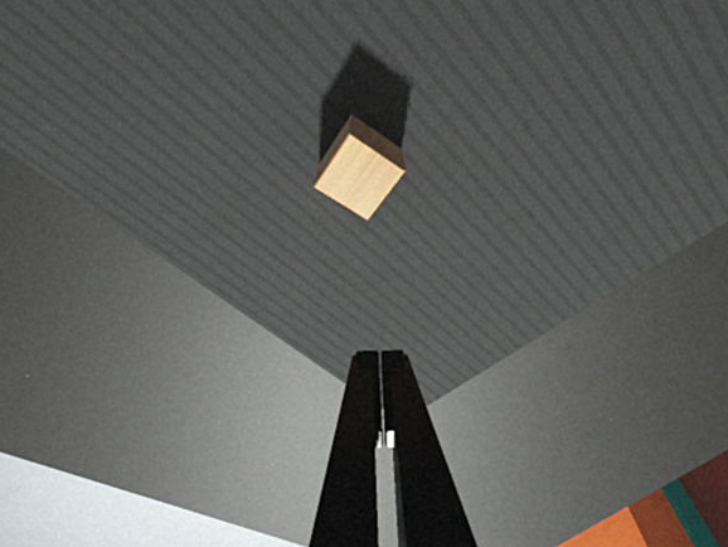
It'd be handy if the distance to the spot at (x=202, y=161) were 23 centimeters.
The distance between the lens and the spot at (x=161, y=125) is 23.5 centimeters.
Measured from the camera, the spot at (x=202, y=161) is 24.6 centimeters away.
